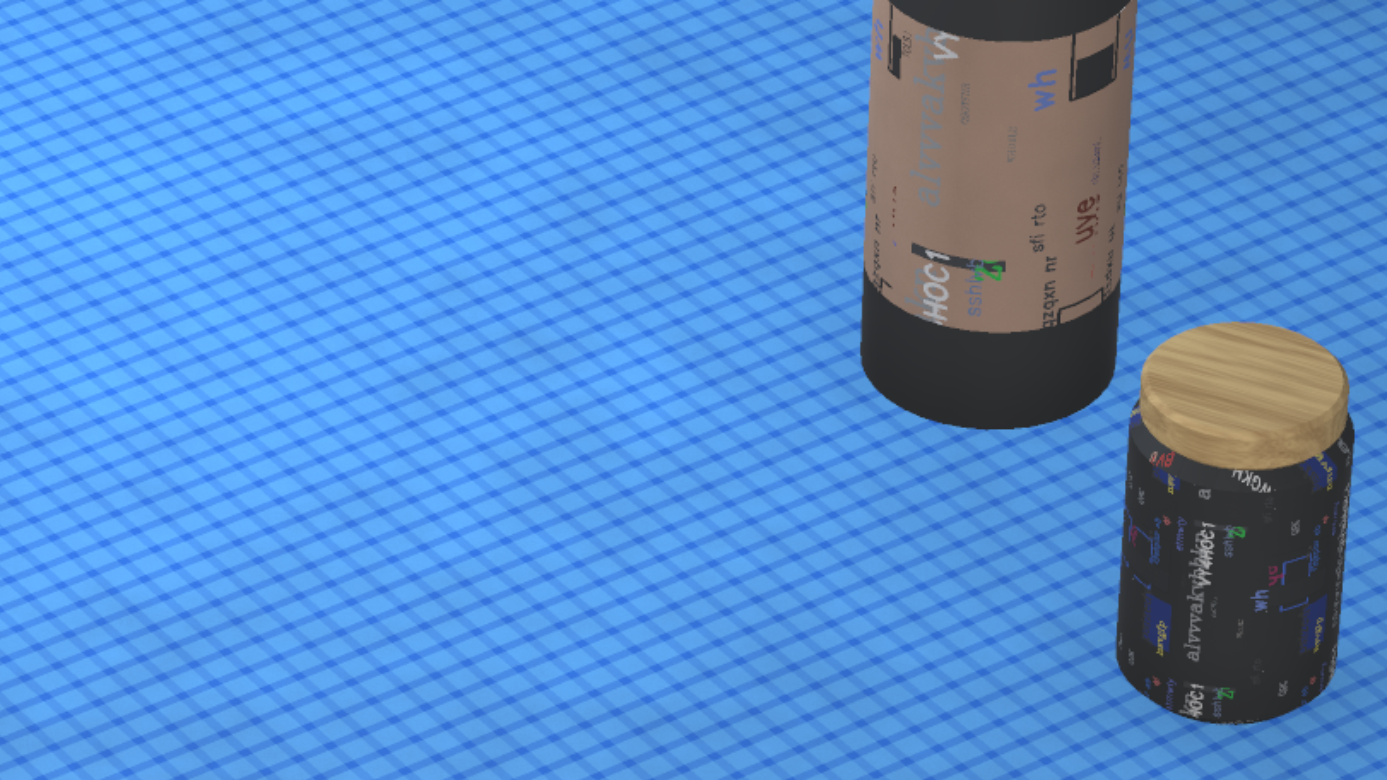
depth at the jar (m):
2.57
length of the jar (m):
0.13
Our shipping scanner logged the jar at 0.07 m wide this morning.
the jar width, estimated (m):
0.07
